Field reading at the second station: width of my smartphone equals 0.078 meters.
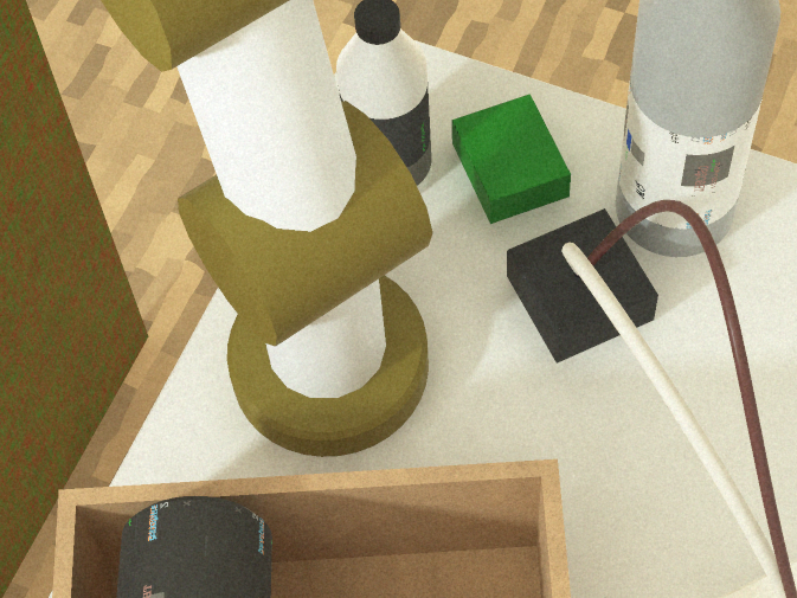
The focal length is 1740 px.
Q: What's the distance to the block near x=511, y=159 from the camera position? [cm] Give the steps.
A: True span ≈ 6.7 cm
Edge pixels: (469, 177), (552, 138)
Span in pixels = √((552 − 469)² + (177 − 138)²) = 92 px
Depth = focal length × true span / span in pixels = 1740 × 6.7 / 92 = 126.7 cm
